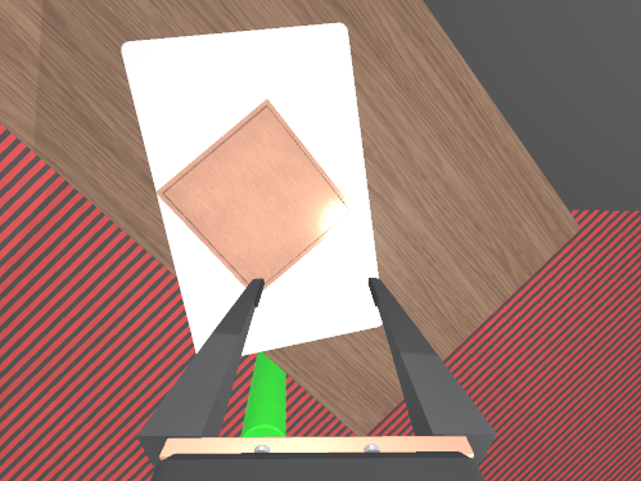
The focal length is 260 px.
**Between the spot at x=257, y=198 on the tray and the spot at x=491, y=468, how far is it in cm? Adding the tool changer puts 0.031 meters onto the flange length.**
Around 218.6 centimeters.

